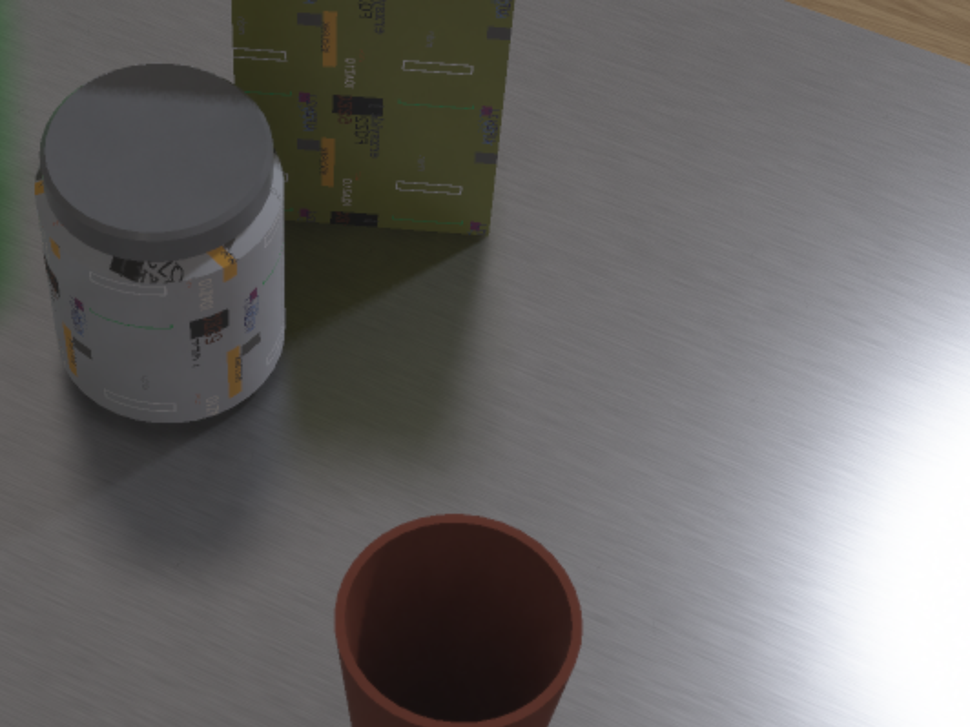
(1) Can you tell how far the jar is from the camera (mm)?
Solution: 731 mm
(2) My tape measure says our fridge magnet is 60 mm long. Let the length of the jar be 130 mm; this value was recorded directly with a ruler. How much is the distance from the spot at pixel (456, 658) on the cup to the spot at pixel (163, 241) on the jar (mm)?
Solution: 168 mm
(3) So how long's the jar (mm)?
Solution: 130 mm
